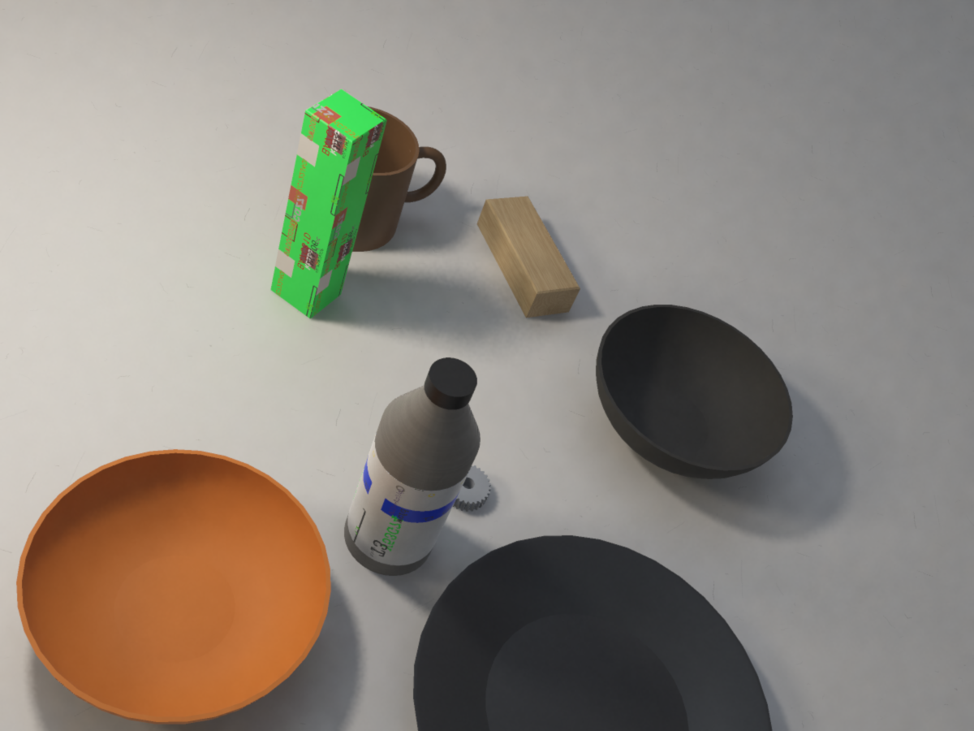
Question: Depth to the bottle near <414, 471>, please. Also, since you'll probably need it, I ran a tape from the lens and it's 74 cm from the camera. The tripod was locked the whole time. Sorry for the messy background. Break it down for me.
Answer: Distance from the camera: about 74.0 cm (from the question)
No estimate is needed, so the answer is 74.0 cm.
